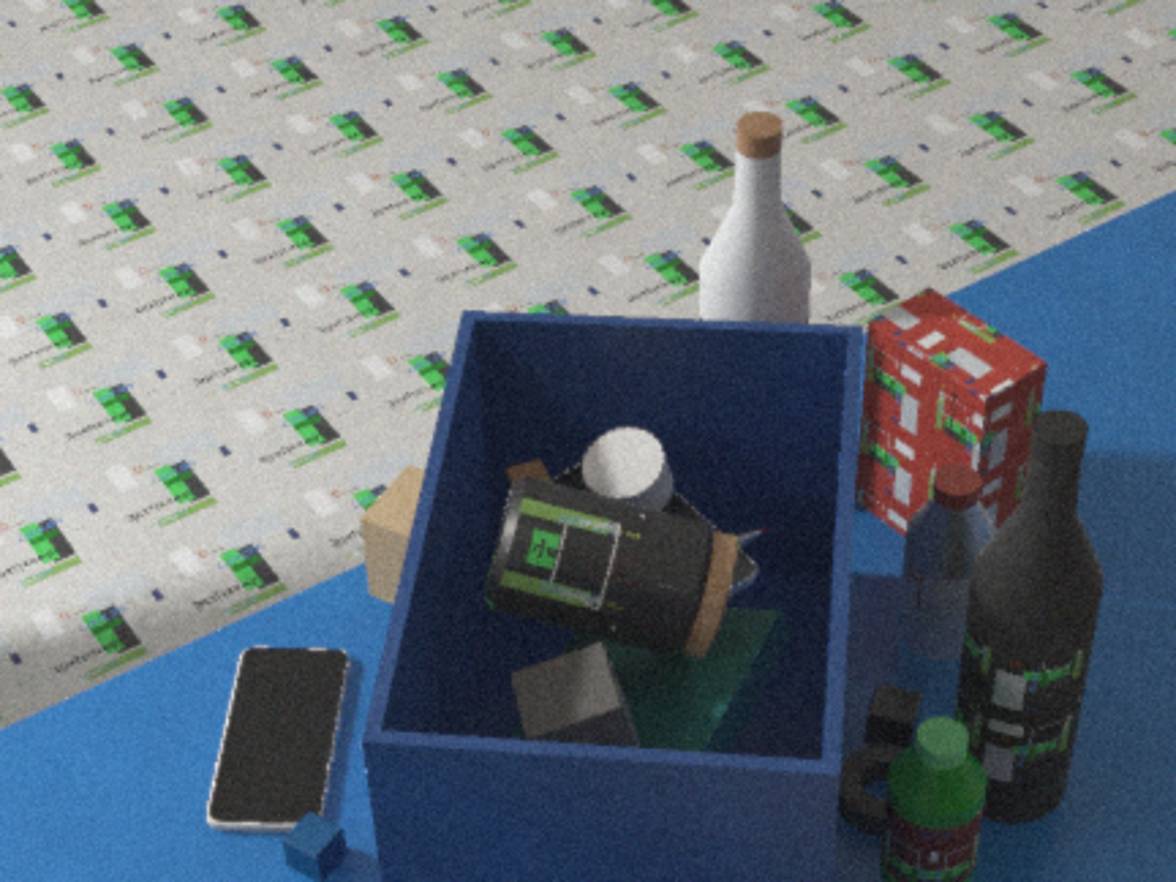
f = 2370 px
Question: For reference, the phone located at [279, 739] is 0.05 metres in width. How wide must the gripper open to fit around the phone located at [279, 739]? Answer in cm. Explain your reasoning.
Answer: Actual span = 5.0 cm, as given
So the width is 5.0 cm.
